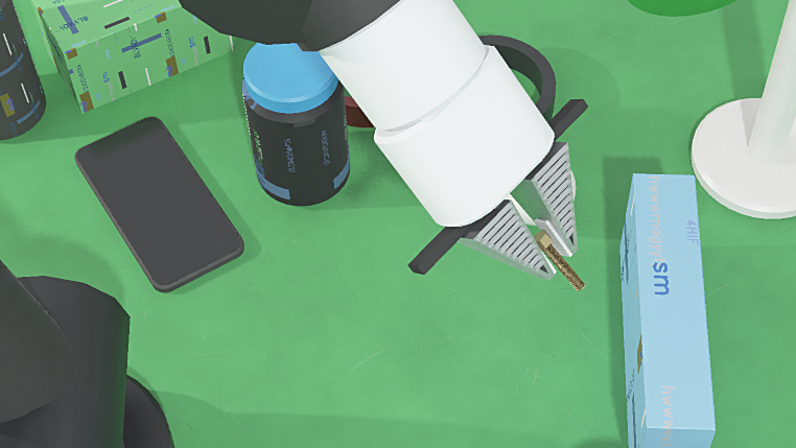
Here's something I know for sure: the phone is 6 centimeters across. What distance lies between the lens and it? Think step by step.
Real size = 6.0 cm, as given
Edges: (117, 228), (200, 177)
Apparent size = sqrt((200 - 117)^2 + (228 - 177)^2) = 97 px
Focal length: about 1450 px
Distance = focal length * real size / apparent size = 1450 * 6.0 / 97 = 89.7 cm
